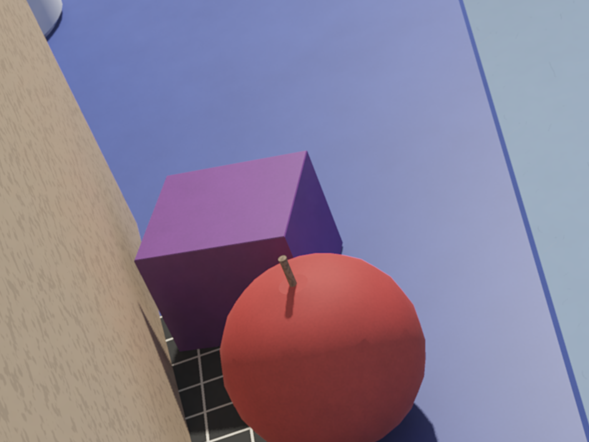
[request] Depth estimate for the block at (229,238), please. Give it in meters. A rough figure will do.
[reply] 0.46 m
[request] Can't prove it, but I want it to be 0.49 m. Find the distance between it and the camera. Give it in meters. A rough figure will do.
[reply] 0.46 m
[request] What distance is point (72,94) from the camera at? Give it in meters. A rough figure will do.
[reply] 0.53 m
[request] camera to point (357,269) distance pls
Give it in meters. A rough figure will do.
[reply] 0.4 m
